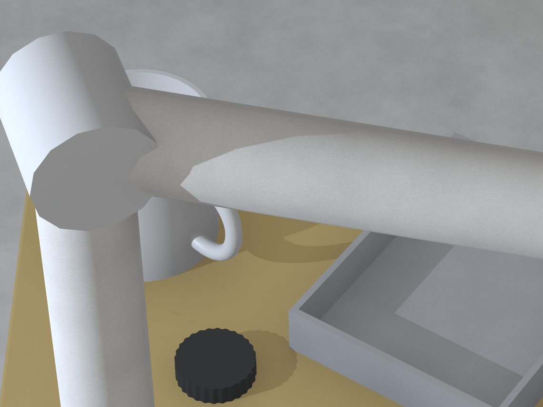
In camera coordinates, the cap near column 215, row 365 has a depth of 136.2 centimetres.
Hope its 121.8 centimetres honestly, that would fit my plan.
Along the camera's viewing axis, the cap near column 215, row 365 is 136.2 centimetres out.
